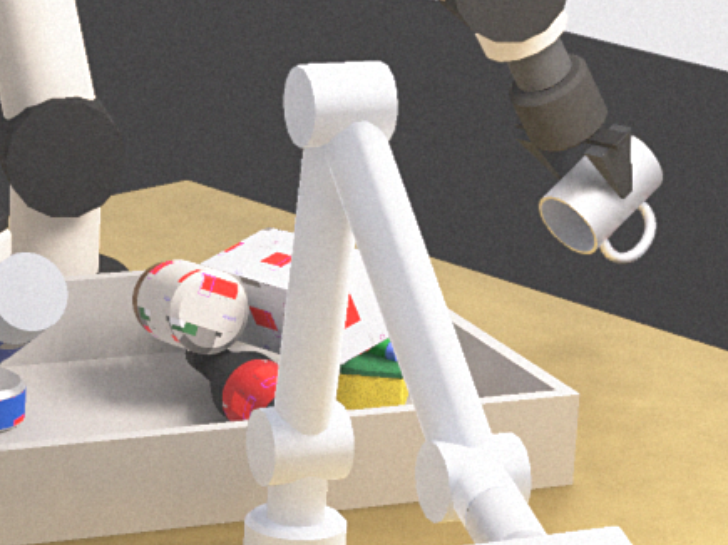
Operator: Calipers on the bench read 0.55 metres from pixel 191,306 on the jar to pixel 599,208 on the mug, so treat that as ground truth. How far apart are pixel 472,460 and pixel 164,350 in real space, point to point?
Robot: It comes to 0.73 metres.
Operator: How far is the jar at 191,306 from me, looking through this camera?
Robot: The depth is 2.95 metres.
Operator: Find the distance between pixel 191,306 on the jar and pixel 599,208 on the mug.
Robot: I get 0.55 metres.
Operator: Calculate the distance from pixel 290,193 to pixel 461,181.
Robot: 0.41 metres
